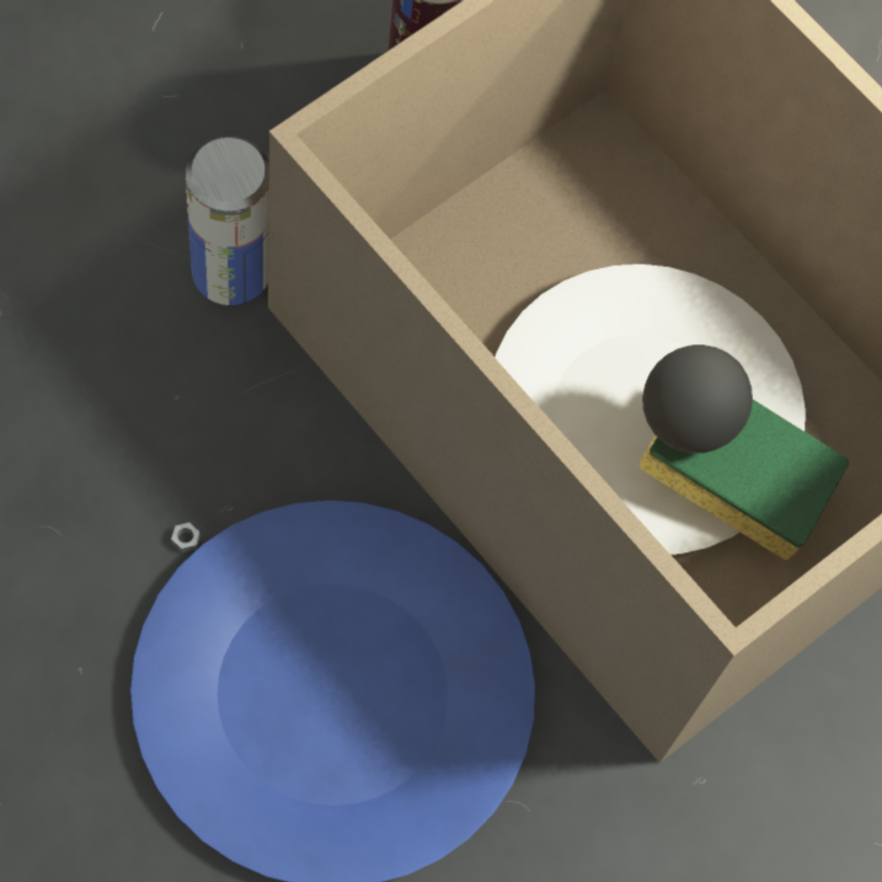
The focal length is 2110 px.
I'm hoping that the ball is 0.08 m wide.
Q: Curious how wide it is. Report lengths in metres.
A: 0.07 m
